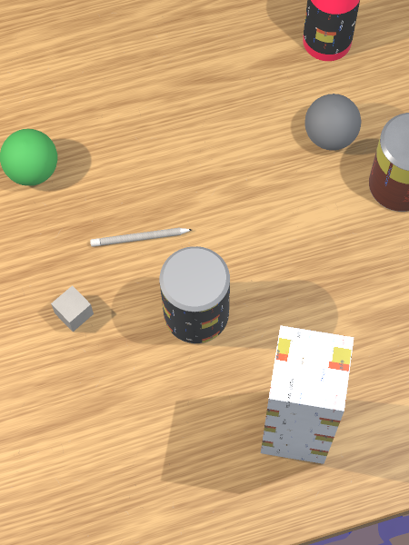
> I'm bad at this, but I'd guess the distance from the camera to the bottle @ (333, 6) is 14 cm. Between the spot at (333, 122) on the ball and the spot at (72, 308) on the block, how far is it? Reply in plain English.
Estimated: 37 cm.
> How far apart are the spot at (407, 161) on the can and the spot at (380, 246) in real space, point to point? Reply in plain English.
They're about 12 cm apart.
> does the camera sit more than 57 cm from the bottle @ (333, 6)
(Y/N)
Y
